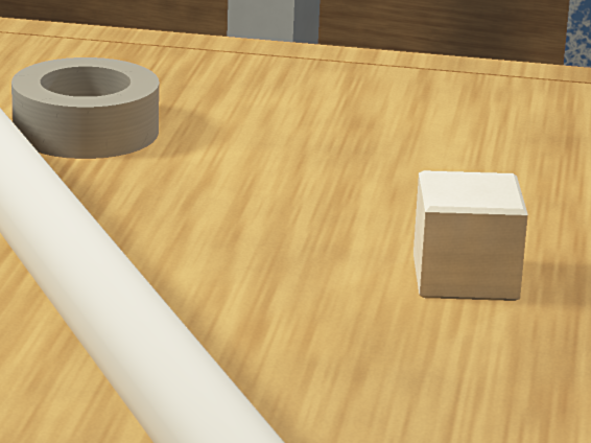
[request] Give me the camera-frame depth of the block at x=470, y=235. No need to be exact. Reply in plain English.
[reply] The depth is 0.58 meters.
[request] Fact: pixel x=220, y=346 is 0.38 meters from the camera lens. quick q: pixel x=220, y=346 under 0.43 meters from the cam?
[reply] yes
